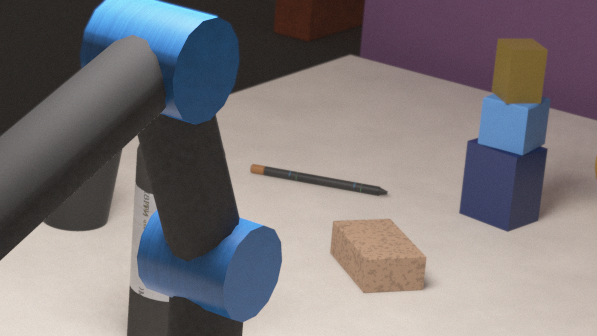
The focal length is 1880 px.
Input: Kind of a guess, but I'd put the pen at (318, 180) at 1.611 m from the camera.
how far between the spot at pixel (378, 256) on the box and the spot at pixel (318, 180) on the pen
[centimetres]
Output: 22.7
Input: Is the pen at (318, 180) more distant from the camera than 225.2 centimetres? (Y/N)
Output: N.
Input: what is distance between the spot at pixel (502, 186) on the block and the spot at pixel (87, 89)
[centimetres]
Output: 65.4
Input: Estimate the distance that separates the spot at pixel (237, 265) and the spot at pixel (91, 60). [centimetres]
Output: 15.7
